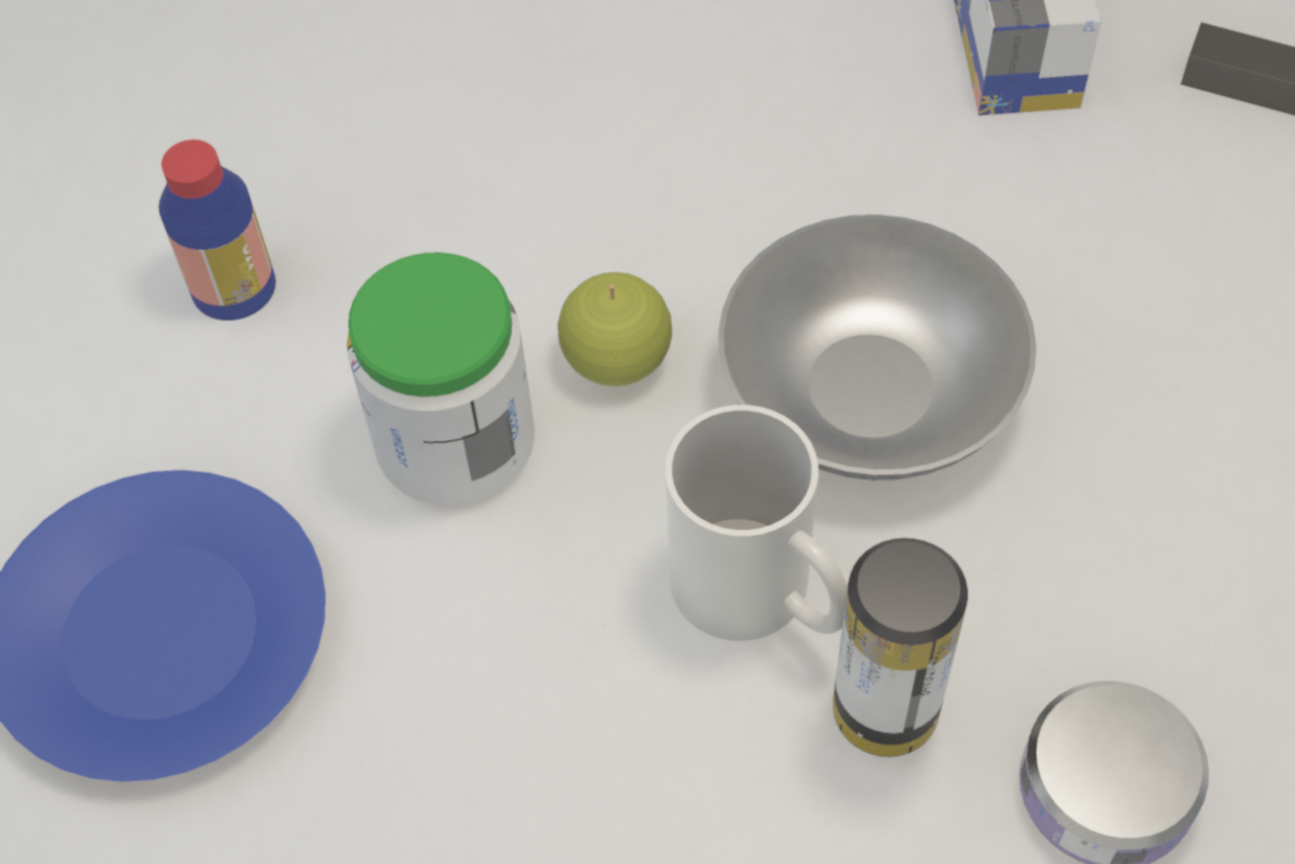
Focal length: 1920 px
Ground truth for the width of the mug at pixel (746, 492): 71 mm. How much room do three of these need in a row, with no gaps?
213 mm
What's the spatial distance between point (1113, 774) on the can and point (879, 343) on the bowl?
287 mm
